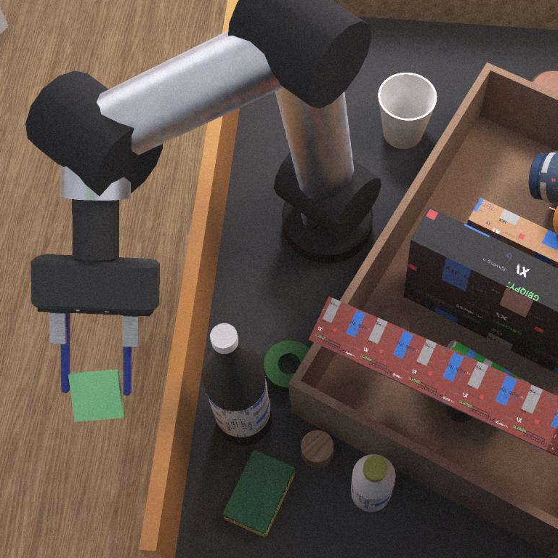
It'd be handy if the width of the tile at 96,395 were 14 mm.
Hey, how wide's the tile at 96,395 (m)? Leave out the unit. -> 0.061
